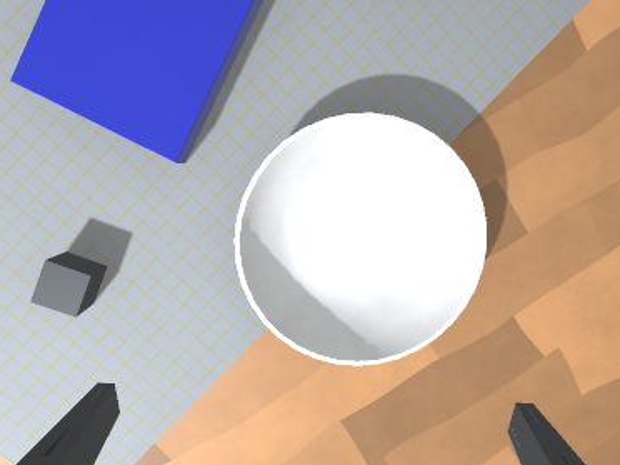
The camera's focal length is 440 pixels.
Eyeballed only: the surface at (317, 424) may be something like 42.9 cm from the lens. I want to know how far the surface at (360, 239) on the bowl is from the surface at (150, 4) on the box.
Roughly 19 cm in a straight line.
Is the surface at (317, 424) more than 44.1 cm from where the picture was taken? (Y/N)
N
